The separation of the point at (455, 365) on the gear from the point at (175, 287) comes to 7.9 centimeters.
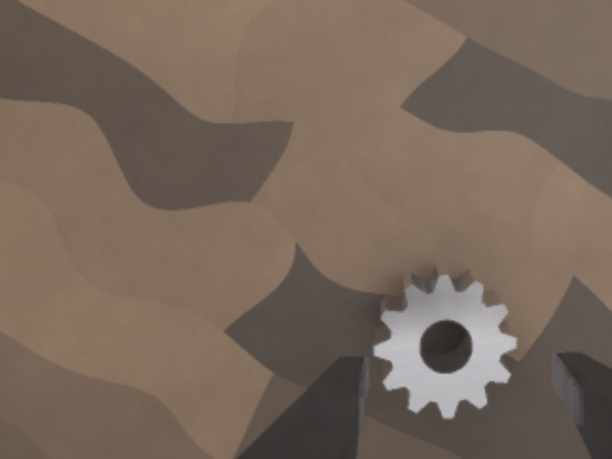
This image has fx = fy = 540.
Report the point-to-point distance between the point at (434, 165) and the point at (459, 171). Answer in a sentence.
I get 0.7 centimeters.
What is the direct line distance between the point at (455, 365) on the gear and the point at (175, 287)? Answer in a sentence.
It's 7.9 centimeters.
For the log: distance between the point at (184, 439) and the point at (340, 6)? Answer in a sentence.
I get 12.6 centimeters.
